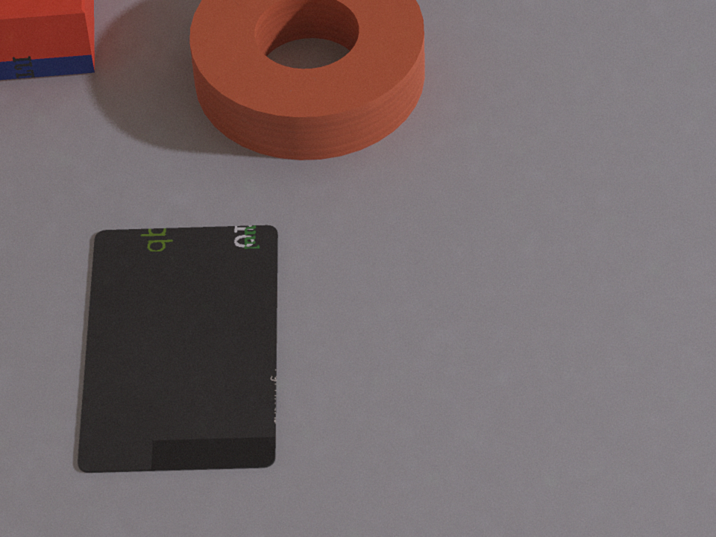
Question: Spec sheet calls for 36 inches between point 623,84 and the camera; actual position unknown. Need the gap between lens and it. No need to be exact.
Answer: 28 inches

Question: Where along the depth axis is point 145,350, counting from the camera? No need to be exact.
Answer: 26 inches

